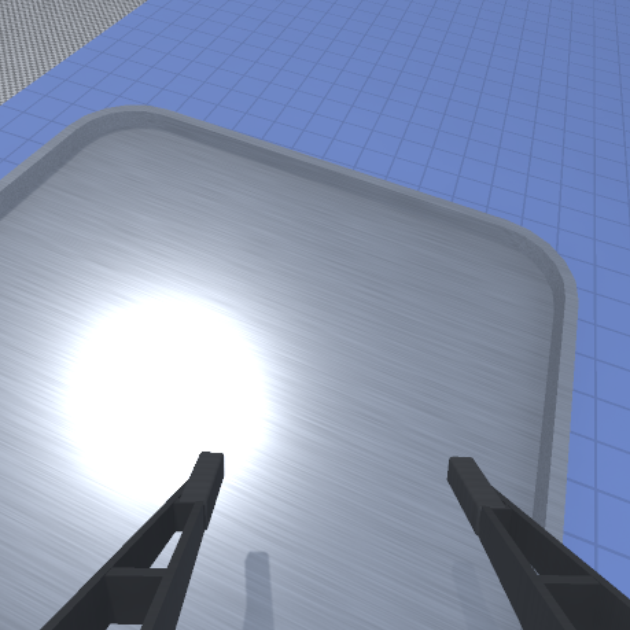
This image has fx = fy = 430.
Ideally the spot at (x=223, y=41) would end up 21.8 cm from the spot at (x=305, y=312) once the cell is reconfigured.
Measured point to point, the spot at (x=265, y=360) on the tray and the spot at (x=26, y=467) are 10.1 cm apart.
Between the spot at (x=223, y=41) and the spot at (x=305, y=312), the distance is 27.1 cm.
